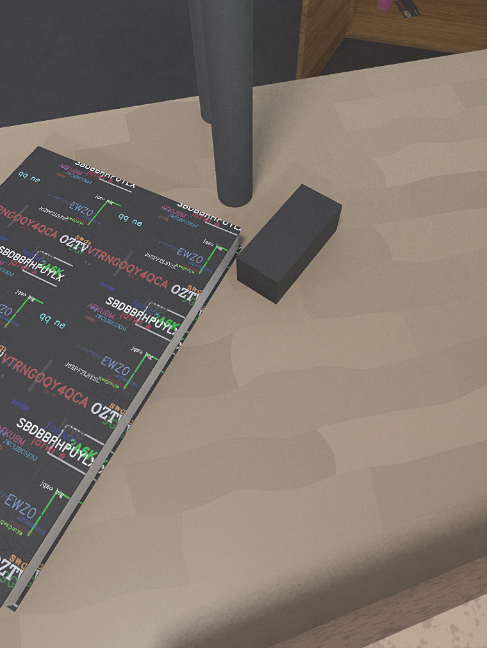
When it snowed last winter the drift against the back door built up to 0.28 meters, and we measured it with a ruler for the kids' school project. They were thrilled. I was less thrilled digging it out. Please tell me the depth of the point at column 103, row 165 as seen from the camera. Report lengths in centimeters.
31.8
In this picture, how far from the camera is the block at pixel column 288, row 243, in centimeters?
26.1
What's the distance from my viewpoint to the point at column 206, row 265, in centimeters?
26.1
